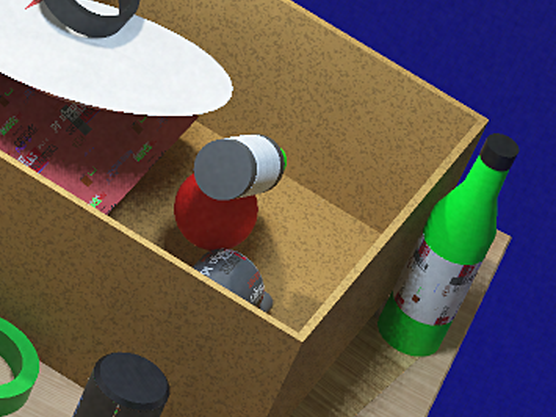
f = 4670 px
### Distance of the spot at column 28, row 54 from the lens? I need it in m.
4.08 m

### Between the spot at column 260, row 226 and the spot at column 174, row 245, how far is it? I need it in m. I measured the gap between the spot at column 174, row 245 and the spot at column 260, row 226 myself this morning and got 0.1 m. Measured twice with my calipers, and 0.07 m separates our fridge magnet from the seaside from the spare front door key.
0.1 m

